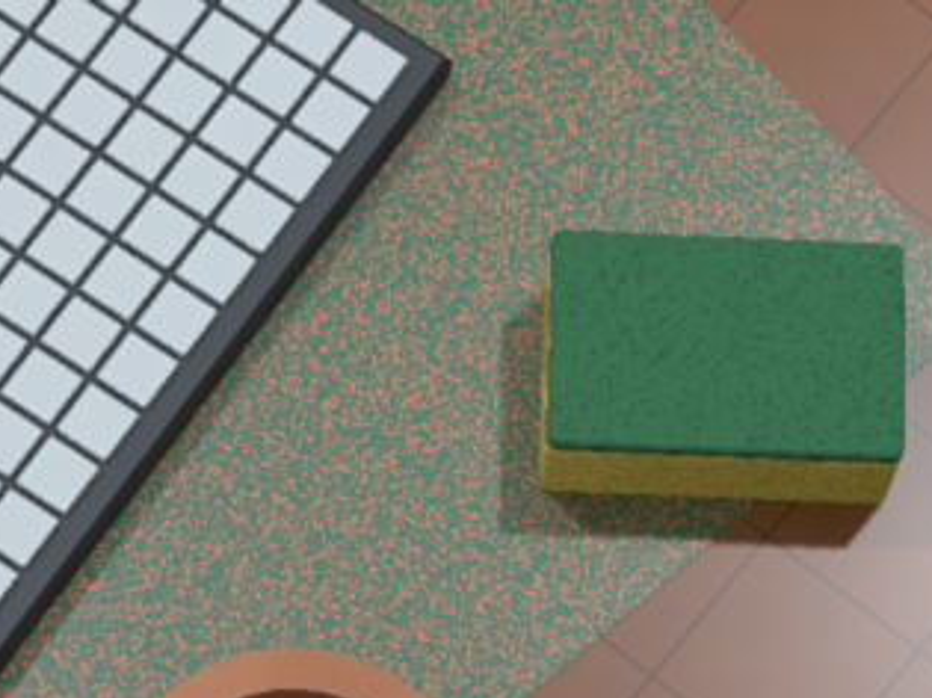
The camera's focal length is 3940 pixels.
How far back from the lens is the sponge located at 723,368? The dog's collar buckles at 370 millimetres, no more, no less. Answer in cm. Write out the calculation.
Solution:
True span ≈ 10.0 cm
Edges: (542, 359), (903, 374)
Span in pixels = √((903 - 542)² + (374 - 359)²) = 361 px
Distance = focal length × true span / span in pixels = 3940 × 10.0 / 361 = 109.1 cm
